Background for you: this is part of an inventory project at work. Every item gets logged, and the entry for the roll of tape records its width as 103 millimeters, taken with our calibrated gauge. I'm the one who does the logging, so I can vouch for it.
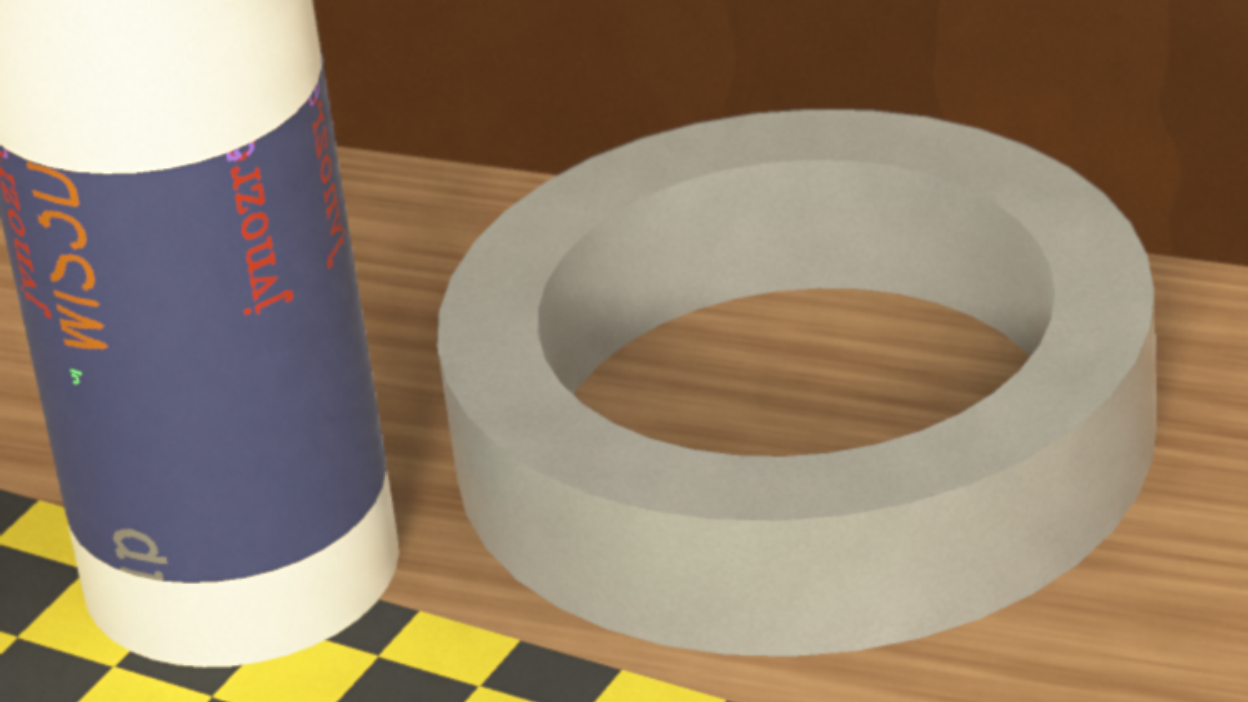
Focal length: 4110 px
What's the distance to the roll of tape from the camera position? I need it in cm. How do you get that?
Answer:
Physical span = 10.3 cm, as given
Edges: (446, 410), (1155, 355)
Apparent span = sqrt((1155 - 446)^2 + (410 - 355)^2) = 711 px
Distance from the camera = focal length * physical span / apparent span = 4110 * 10.3 / 711 = 59.5 cm
